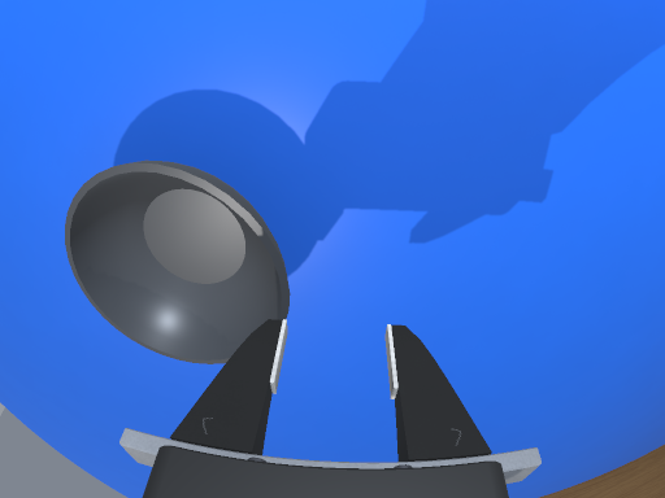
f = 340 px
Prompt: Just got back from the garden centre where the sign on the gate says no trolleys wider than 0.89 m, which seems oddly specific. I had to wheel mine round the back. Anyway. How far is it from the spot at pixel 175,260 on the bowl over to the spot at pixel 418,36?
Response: The distance is about 0.143 m.

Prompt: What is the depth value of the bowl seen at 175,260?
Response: Approximately 0.155 m.

